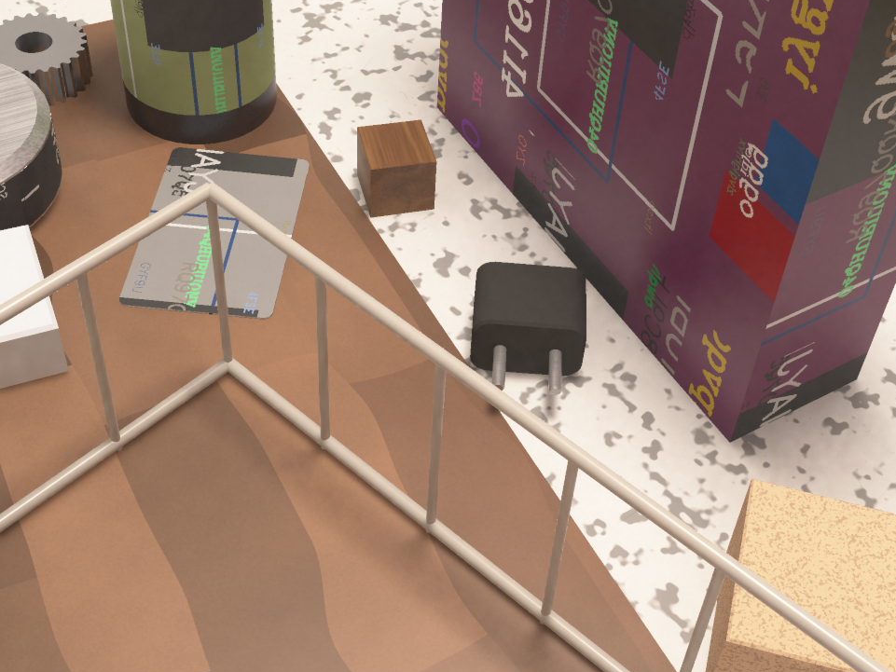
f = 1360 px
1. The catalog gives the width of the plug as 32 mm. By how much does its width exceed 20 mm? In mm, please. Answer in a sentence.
That comes to 12 mm.
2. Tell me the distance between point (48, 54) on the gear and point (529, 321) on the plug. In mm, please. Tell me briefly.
Straight line: 199 mm.
